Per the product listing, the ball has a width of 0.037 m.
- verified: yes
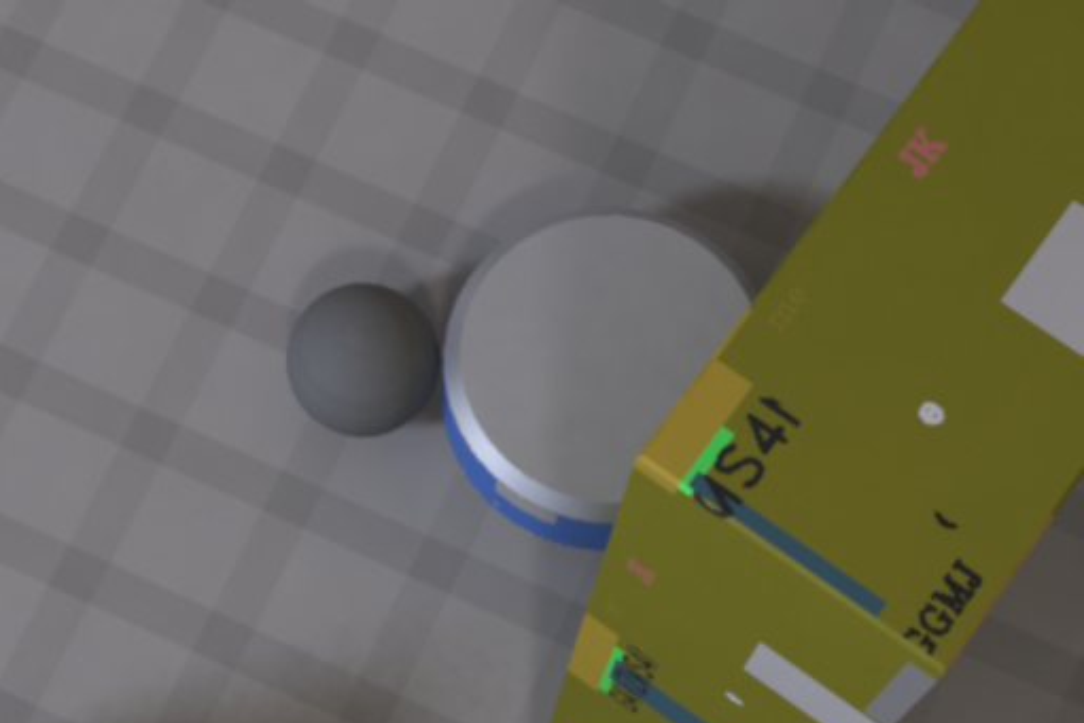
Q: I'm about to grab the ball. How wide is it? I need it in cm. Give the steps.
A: True size ≈ 3.7 cm (as stated)
So the width is 3.7 cm.
